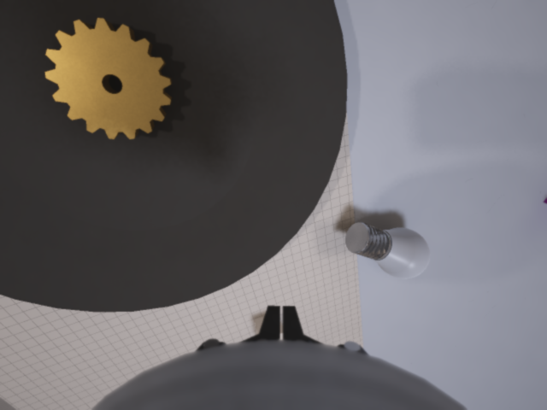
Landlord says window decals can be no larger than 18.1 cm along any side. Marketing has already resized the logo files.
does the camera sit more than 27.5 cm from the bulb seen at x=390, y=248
no
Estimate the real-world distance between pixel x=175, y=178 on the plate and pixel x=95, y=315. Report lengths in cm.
12.8 cm
